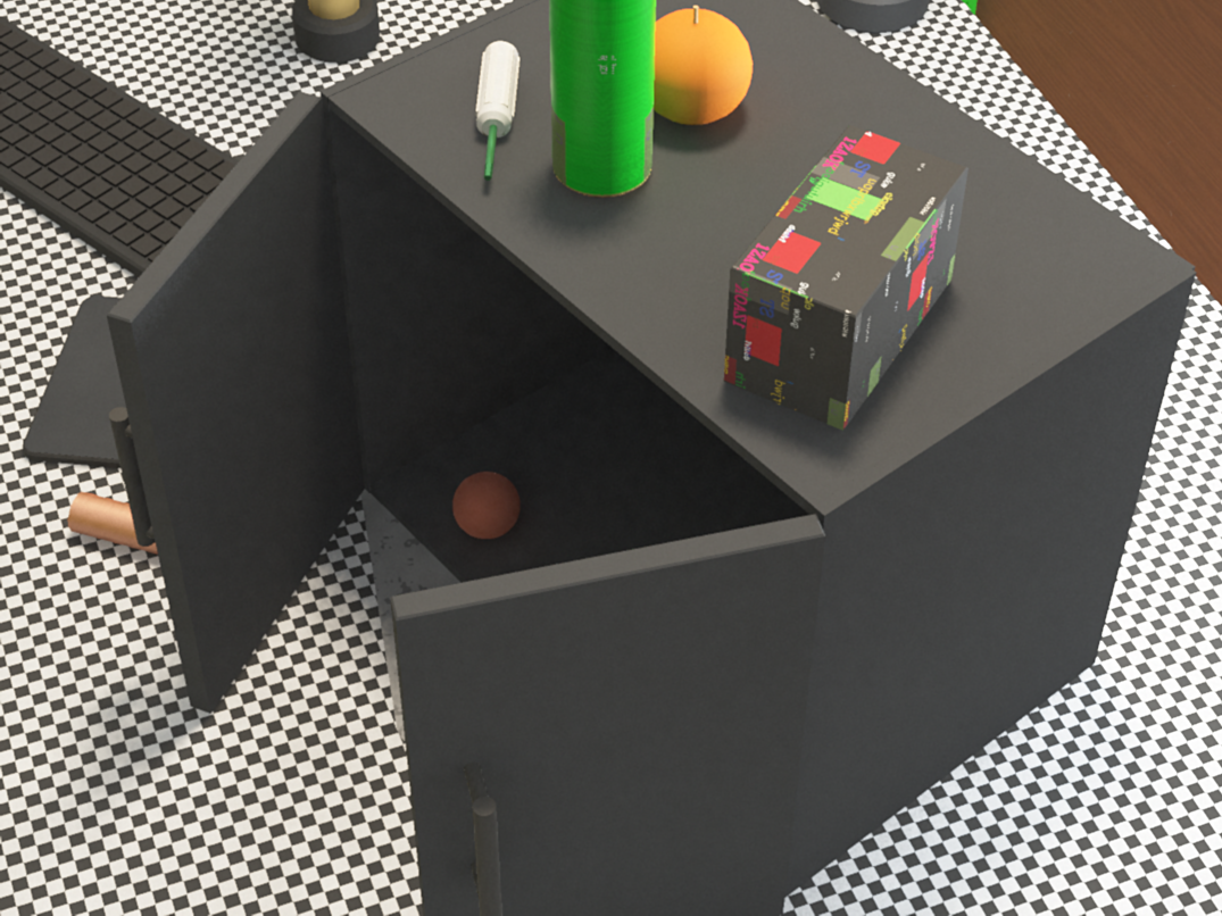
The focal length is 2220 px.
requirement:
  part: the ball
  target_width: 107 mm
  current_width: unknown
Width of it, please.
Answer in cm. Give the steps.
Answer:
Depth ≈ 140.1 cm
Endpoints: (452, 505), (518, 505)
Span in the image = 518 − 452 = 66 px
Physical span = depth × span in the image / focal length = 140.1 × 66 / 2220 = 4.2 cm
